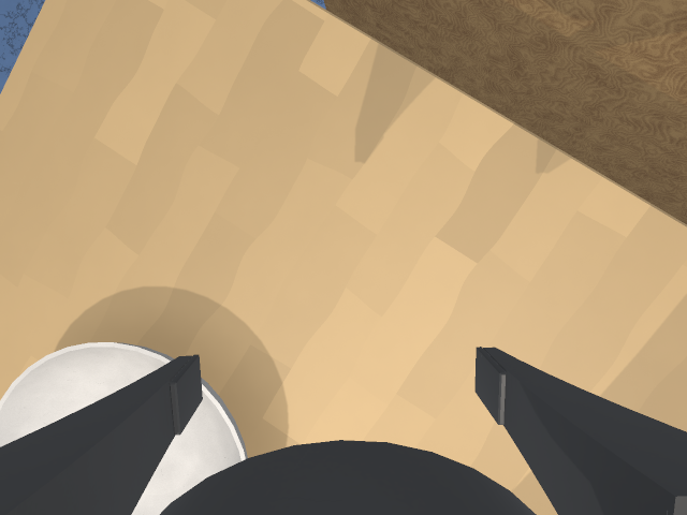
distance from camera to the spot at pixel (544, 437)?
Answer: 10.8 centimeters
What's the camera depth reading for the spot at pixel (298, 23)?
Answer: 28.9 centimeters
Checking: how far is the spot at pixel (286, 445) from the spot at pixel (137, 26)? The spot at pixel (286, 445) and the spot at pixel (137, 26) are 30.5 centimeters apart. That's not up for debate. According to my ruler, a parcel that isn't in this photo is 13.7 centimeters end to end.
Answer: 30.5 centimeters
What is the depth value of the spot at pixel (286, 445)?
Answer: 29.5 centimeters
